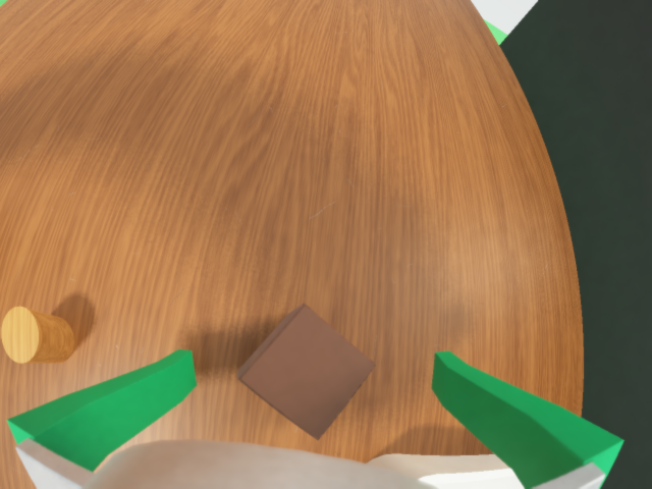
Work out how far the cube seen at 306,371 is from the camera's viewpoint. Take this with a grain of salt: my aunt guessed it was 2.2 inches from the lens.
About 4.5 inches.

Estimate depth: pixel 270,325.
Estimated at 6.2 inches.

